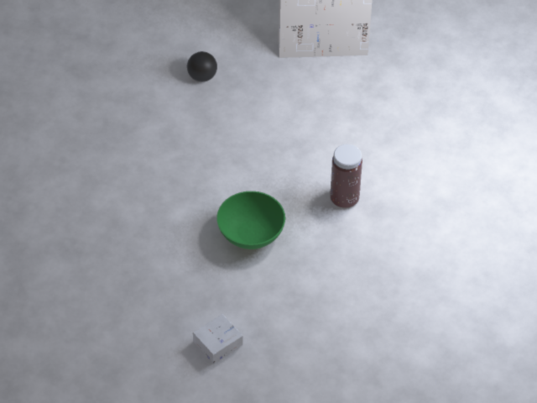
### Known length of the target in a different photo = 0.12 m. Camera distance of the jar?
3.65 m

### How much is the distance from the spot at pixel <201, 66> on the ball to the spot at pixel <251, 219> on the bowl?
0.4 m

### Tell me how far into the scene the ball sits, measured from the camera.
3.91 m

